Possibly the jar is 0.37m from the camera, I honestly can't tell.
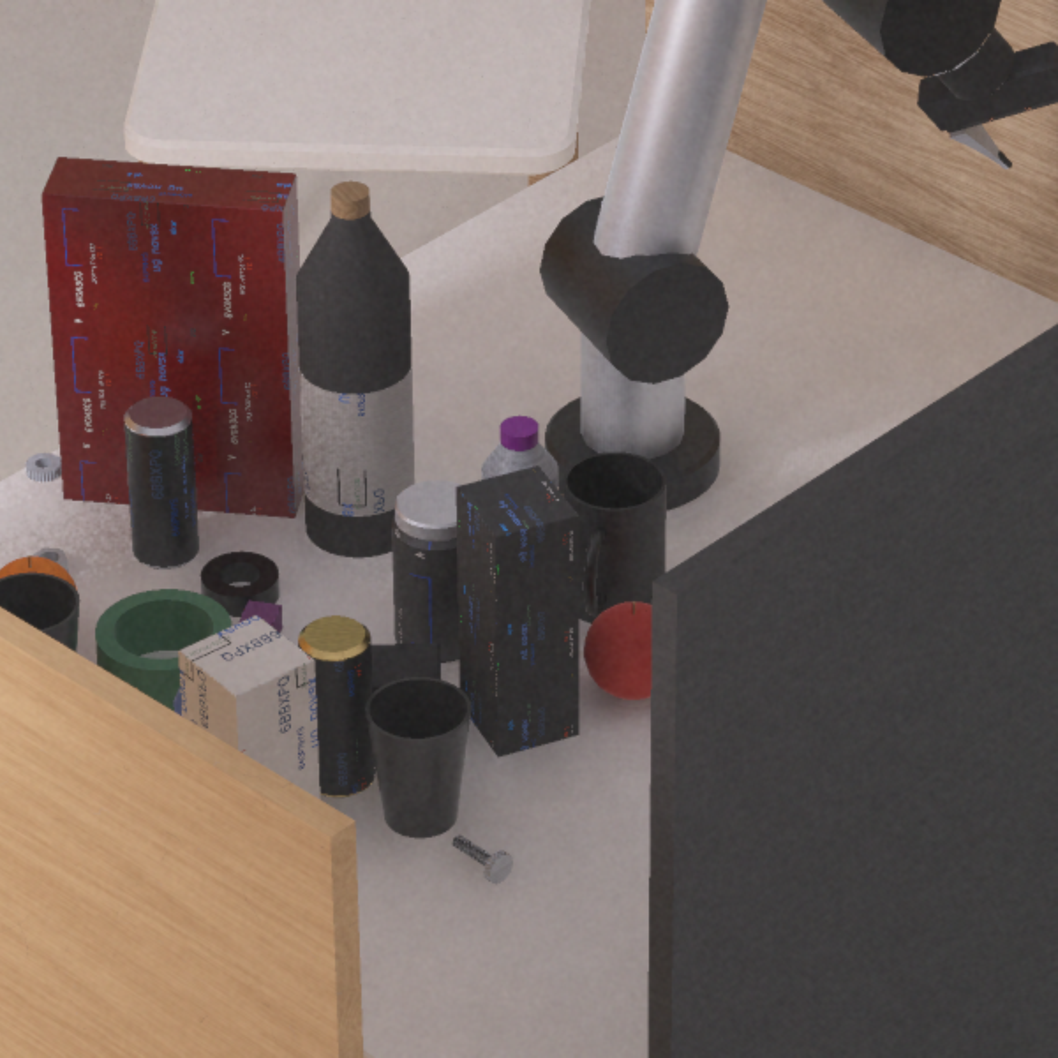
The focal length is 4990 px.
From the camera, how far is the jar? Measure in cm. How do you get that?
True span ≈ 4.9 cm
Endpoints: (393, 570), (455, 571)
Span in the image = sqrt((455 - 393)^2 + (571 - 570)^2) = 62 px
Distance = focal length * true span / span in the image = 4990 * 4.9 / 62 = 394.4 cm
